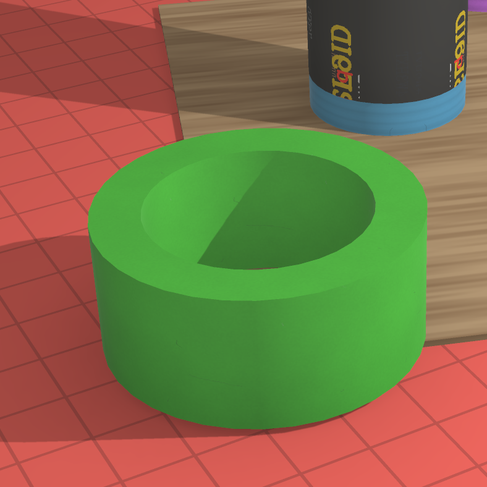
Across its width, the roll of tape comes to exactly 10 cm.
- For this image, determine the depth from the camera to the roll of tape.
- 42.7 cm
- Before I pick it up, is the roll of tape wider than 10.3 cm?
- no
